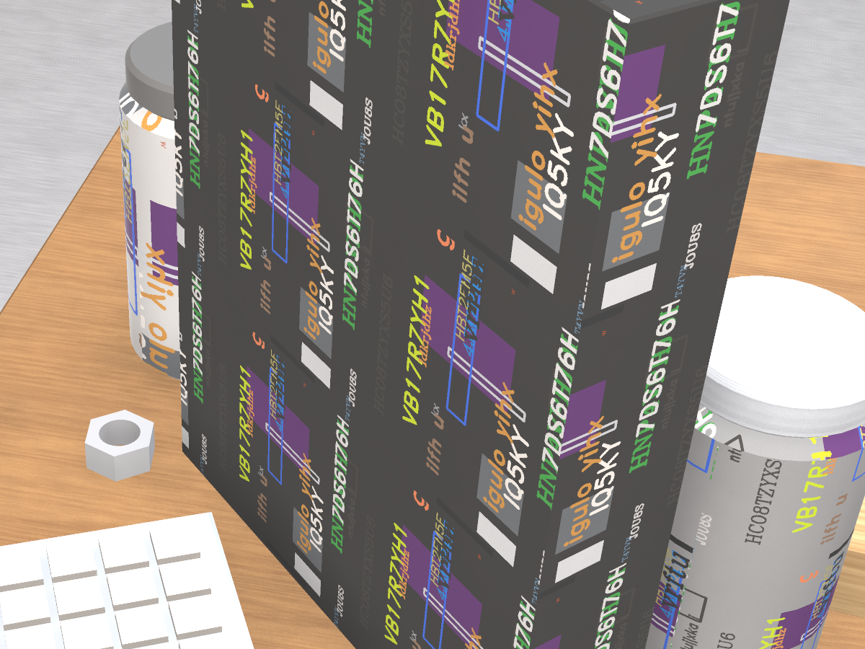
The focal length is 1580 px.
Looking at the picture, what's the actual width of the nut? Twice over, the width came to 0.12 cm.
I think there's been a mix-up: it looks like 2.7 cm, not 0.12 cm.
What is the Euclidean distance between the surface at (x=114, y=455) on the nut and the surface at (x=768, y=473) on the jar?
27.1 cm
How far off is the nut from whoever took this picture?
62.9 cm
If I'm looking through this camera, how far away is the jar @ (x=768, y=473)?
48.6 cm
